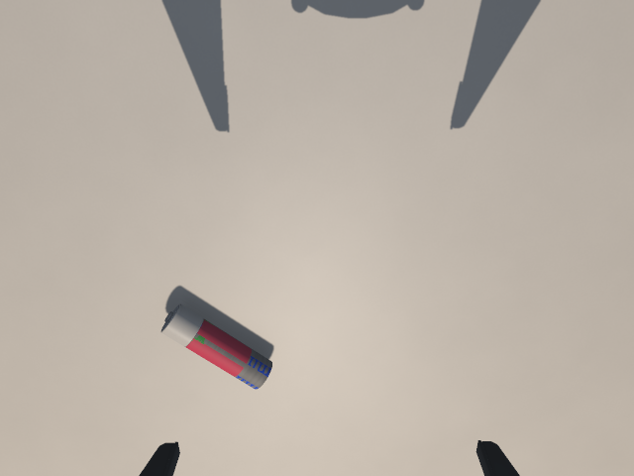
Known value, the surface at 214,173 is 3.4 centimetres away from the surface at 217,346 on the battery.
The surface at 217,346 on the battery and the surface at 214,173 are 3.4 centimetres apart.
